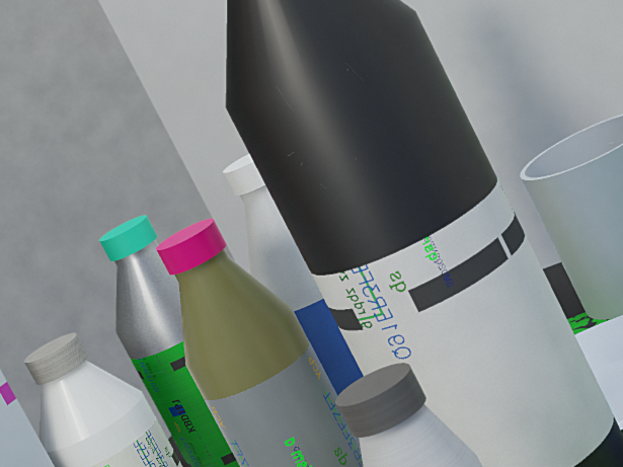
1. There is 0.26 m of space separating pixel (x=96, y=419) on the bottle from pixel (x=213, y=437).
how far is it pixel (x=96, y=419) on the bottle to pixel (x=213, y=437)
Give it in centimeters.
26cm
